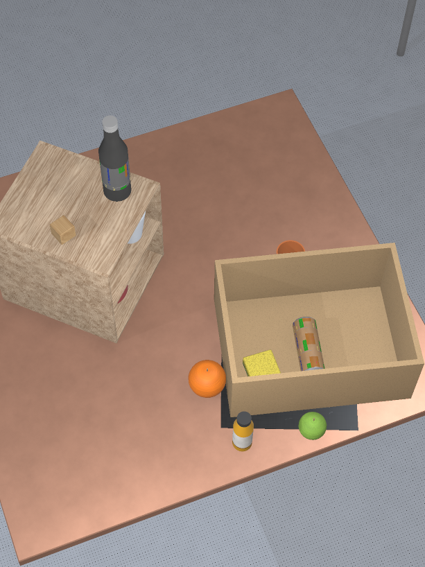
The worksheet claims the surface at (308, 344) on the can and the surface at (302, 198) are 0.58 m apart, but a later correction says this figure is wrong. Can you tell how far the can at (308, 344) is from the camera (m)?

I'd say 2.45 m.

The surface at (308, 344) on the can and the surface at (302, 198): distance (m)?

Somewhere around 0.44 m.

